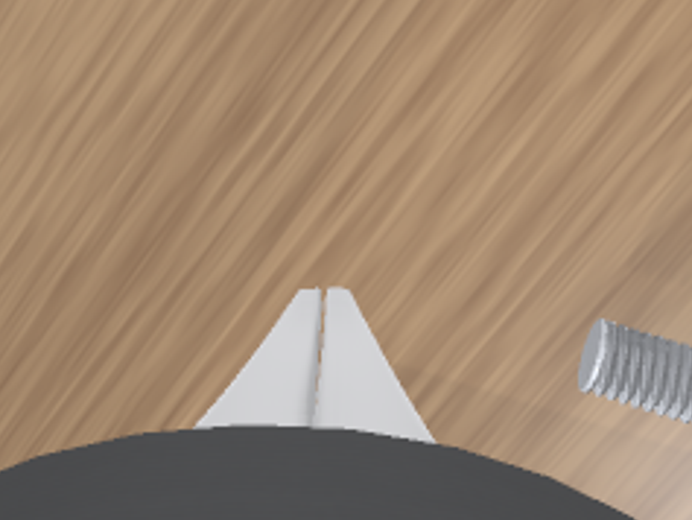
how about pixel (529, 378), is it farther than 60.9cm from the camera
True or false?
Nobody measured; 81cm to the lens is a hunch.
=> False
